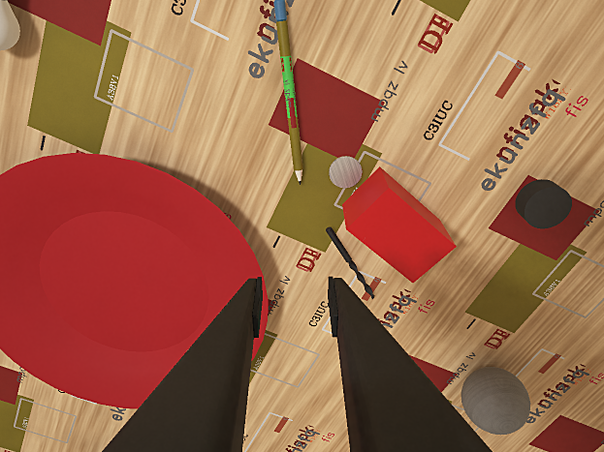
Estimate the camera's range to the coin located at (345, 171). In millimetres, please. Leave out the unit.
321
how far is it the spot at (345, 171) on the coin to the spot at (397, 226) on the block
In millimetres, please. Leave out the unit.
59
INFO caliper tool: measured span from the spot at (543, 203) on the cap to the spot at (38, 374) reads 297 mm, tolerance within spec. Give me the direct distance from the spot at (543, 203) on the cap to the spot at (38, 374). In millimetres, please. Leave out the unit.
297
